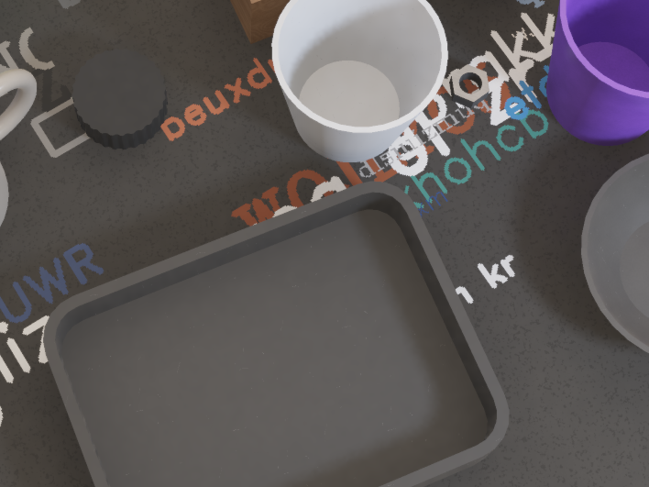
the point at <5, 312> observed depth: 780 mm.
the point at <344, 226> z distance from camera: 800 mm.
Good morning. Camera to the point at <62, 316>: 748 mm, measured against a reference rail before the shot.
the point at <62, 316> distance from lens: 748 mm.
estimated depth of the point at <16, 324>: 778 mm.
